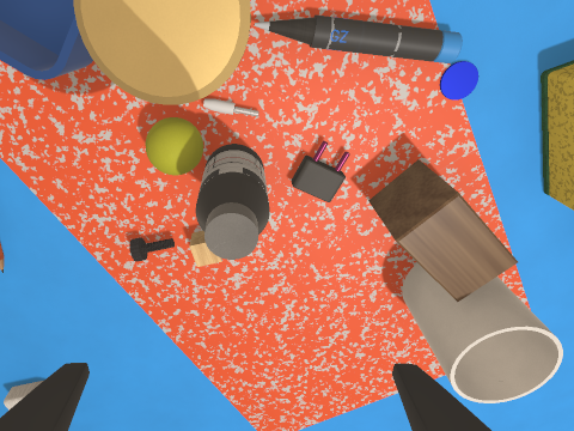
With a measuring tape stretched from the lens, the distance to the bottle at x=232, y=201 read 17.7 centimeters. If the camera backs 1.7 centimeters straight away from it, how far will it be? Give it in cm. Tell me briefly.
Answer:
Going by the figure you gave, it's 19.4 centimeters.
